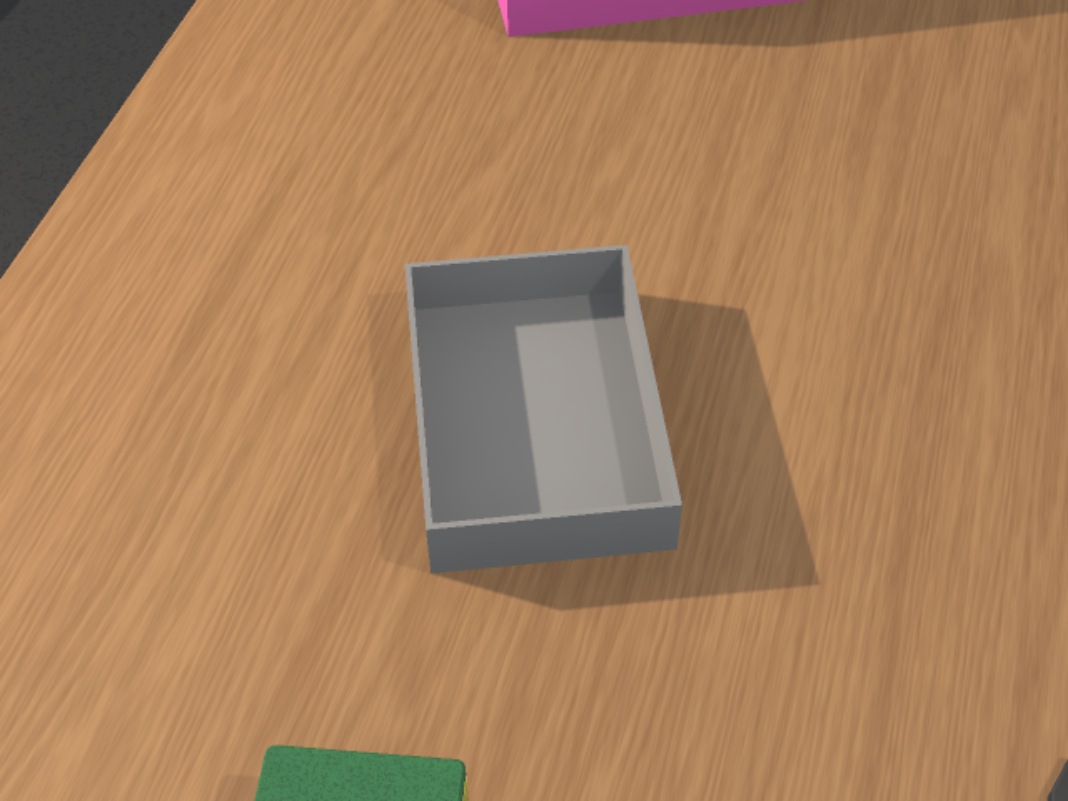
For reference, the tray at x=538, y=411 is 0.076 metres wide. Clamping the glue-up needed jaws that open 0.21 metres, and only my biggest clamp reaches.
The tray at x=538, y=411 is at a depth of 0.48 metres.
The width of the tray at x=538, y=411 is 0.076 metres.
